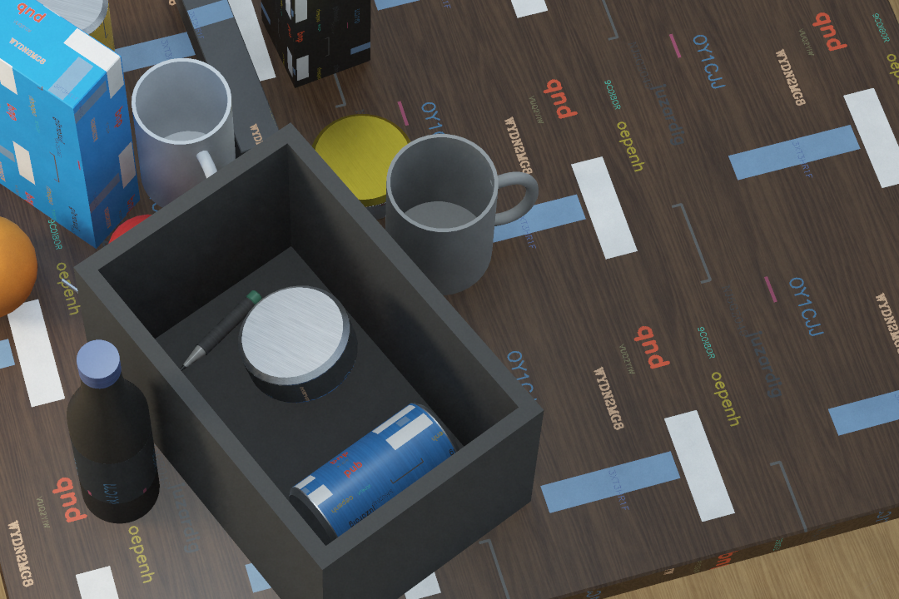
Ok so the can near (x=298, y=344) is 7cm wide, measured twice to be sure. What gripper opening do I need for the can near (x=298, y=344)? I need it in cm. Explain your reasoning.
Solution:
Real span = 7.0 cm, as given
No estimate is needed, so the answer is 7.0 cm.
